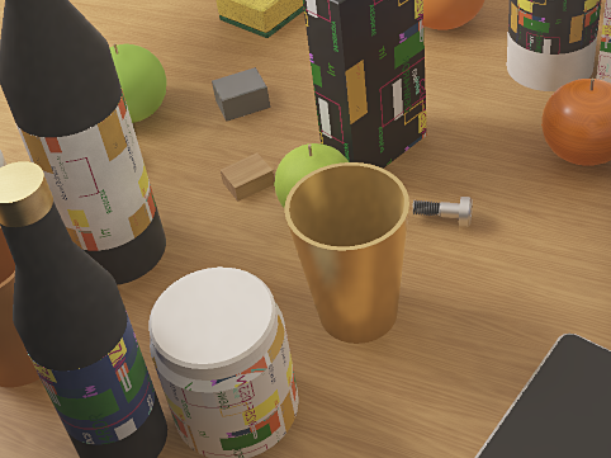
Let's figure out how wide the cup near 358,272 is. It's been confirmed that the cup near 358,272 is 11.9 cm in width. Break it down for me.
Actual size ≈ 11.9 cm (given)
Answer: 11.9 cm
